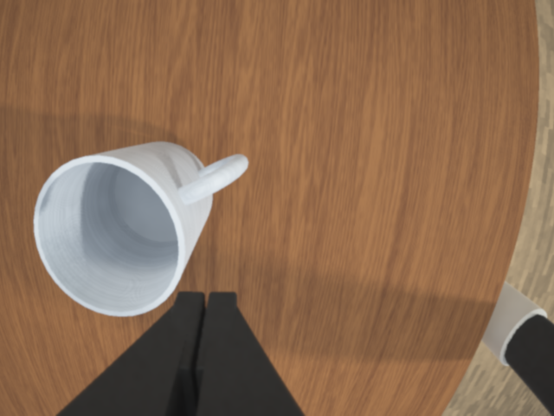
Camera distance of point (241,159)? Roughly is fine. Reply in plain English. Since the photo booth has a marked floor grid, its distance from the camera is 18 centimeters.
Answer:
The z-distance from the camera to point (241,159) is 18 centimeters.
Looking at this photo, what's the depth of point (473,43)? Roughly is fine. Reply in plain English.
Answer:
The camera is separated from point (473,43) by 24 centimeters.
